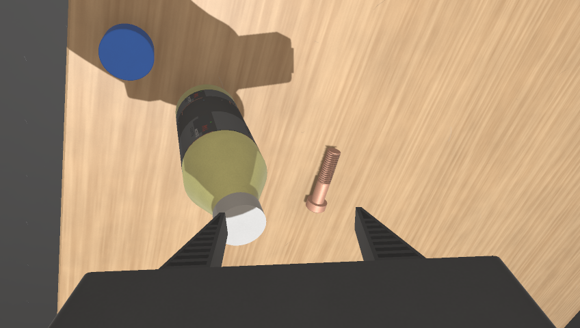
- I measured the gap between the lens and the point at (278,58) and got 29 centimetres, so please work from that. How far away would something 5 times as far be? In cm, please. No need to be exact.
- 145 centimetres
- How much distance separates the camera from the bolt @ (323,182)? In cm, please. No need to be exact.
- 35 centimetres
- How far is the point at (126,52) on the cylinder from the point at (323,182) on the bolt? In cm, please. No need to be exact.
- 20 centimetres
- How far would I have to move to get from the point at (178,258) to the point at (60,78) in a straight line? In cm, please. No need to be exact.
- 87 centimetres
